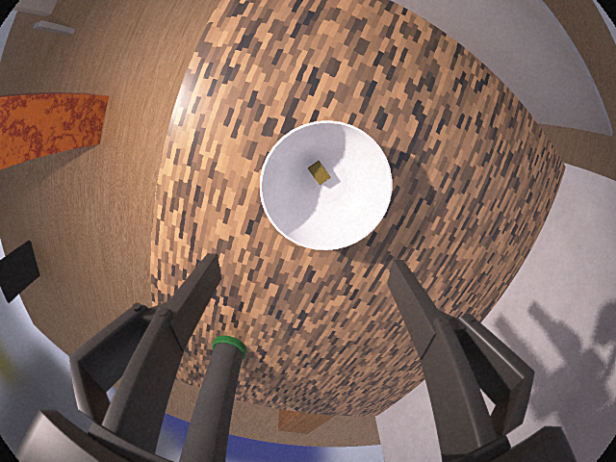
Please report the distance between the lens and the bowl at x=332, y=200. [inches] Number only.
14.7

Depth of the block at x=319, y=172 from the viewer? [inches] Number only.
13.4

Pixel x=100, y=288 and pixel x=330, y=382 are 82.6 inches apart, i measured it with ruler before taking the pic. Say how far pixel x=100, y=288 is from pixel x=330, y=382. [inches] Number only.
82.6

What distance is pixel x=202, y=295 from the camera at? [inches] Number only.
4.3

